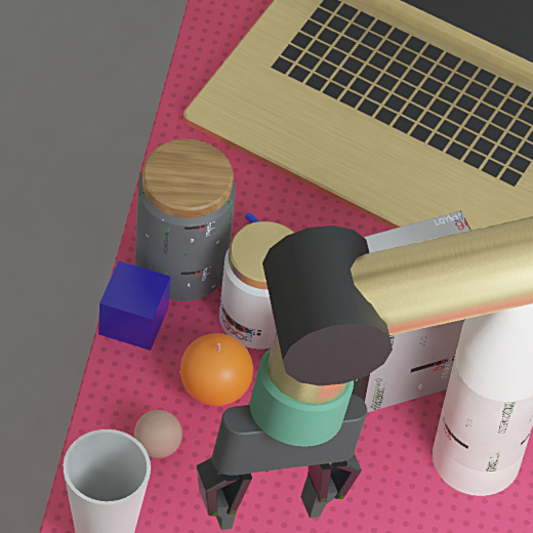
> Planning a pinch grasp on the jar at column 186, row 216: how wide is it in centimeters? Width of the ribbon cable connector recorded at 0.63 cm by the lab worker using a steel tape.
8 cm
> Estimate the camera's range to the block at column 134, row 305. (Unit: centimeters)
212 cm
